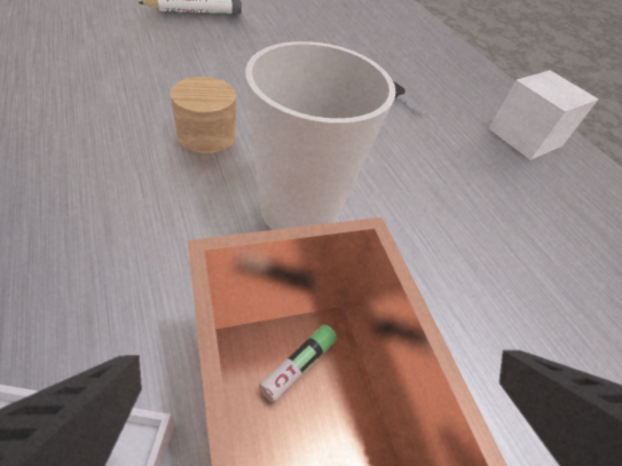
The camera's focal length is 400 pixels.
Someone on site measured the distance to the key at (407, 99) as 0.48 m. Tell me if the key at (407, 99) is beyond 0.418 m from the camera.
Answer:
yes
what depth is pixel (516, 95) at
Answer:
0.429 m
